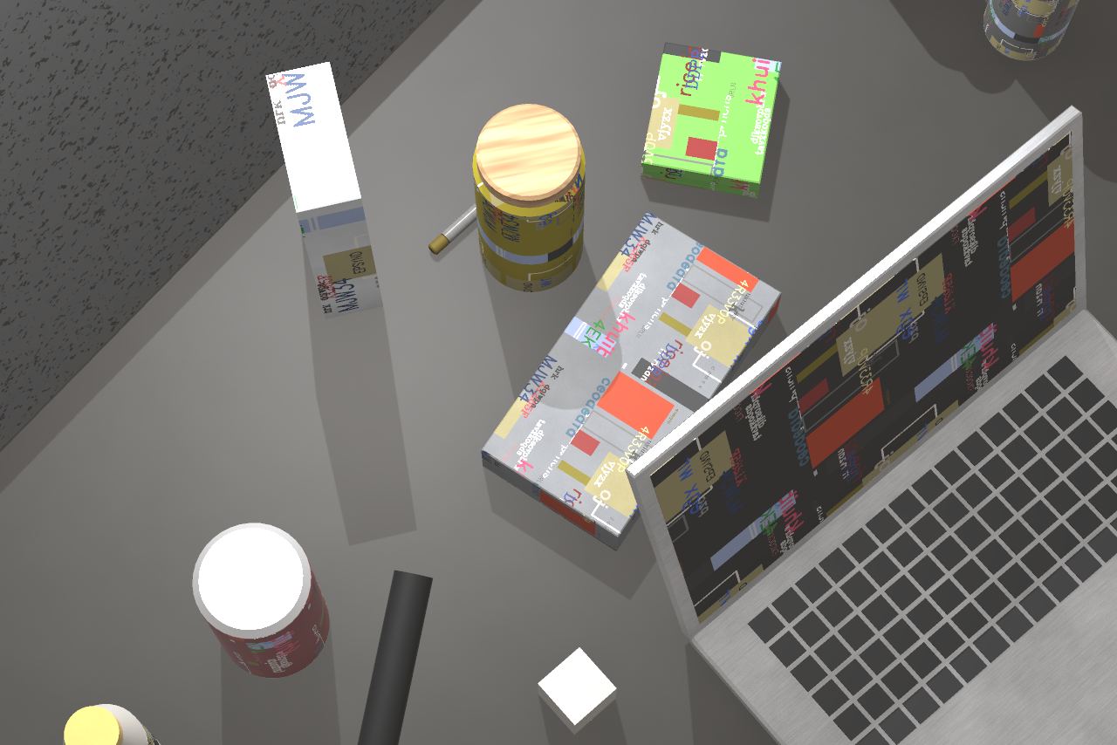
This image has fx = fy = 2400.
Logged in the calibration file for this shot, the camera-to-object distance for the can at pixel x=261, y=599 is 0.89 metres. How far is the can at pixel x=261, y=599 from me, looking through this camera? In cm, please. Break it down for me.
Distance ≈ 89.0 cm (your figure)
Answer: 89.0 cm
